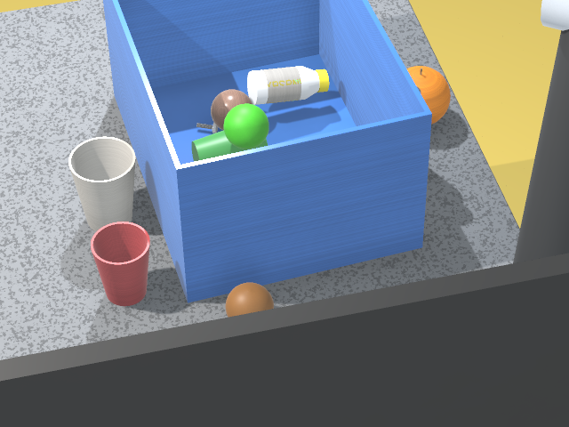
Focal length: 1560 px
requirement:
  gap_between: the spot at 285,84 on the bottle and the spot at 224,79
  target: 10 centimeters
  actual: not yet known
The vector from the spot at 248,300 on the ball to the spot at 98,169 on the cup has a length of 29 centimeters.
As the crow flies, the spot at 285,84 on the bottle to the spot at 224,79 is 14 centimeters.
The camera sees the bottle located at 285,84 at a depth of 205 centimeters.
